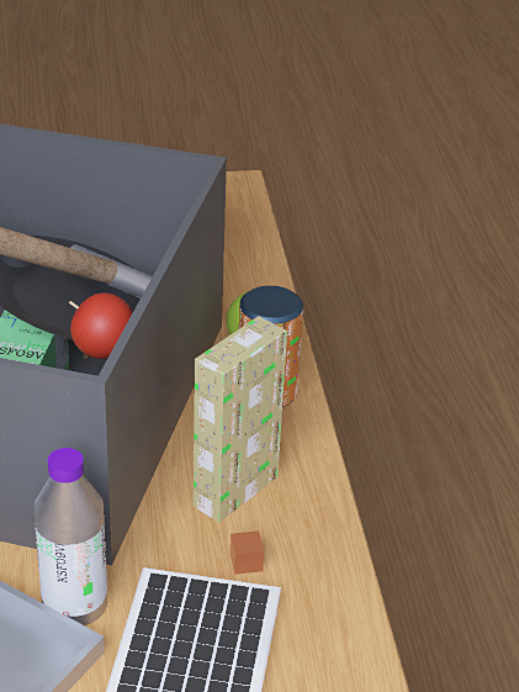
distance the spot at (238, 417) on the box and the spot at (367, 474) around 1.19 meters
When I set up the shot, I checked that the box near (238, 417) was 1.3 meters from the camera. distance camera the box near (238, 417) 1.3 meters
